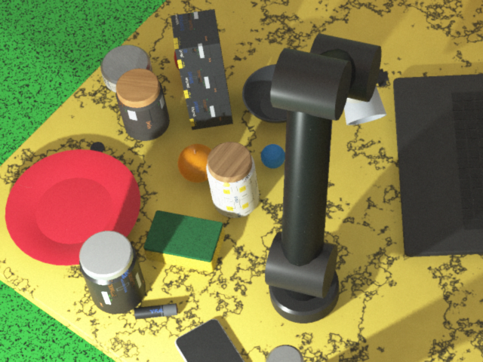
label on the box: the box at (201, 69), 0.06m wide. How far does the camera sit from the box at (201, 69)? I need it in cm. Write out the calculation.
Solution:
Real span ≈ 6.0 cm (from the question)
Edge pixels: (180, 73), (223, 66)
Apparent span = √((223 − 180)² + (73 − 66)²) = 44 px
Focal length ≈ 1410 px
Depth = focal length × real span ÷ apparent span = 1410 × 6.0 ÷ 44 = 192.3 cm
